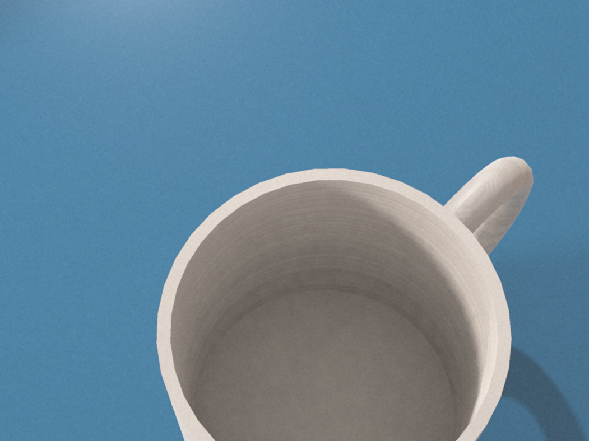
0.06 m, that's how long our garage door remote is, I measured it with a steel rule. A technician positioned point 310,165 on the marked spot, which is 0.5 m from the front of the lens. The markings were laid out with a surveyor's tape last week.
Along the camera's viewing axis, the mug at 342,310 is 0.47 m out.
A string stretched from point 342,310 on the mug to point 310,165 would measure 0.07 m.
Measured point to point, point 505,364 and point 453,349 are 0.08 m apart.
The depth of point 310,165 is 0.5 m.
